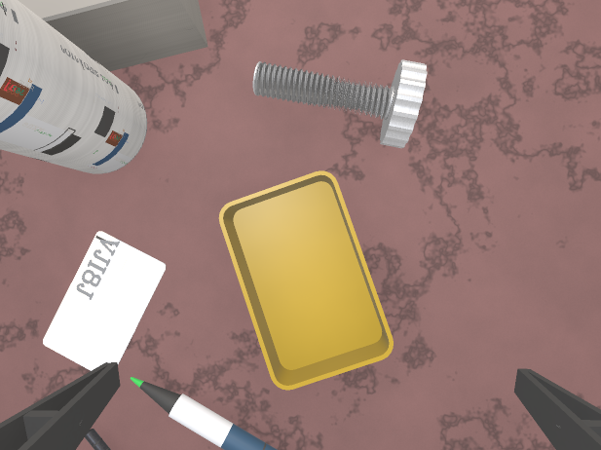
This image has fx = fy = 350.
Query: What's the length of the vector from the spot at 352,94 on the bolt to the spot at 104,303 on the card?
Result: I'd say 20.9 cm.
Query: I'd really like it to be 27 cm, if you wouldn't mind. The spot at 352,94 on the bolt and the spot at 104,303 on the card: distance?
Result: I'd say 20.9 cm.
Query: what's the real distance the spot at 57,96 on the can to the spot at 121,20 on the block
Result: roughly 6.9 cm
